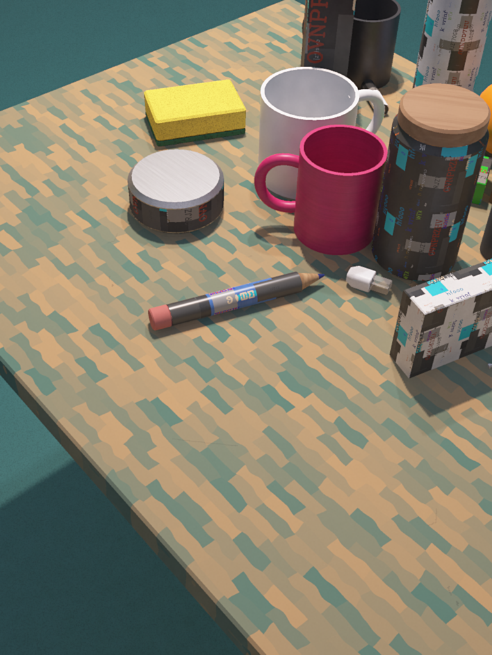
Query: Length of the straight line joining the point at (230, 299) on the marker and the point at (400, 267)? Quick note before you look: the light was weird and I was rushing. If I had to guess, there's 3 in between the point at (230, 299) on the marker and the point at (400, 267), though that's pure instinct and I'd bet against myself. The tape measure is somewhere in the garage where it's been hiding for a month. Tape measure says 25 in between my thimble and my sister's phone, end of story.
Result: ~6 in.
